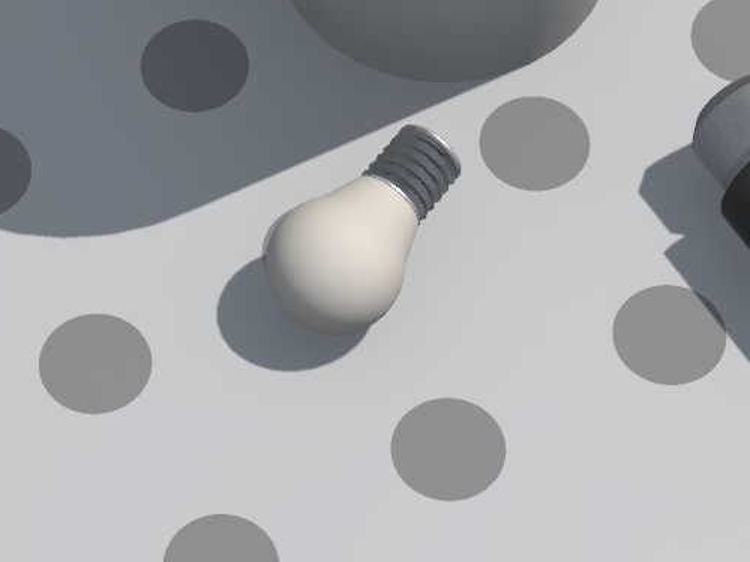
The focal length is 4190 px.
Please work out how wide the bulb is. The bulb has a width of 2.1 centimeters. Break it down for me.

Actual size ≈ 2.1 cm (given)
Answer: 2.1 cm
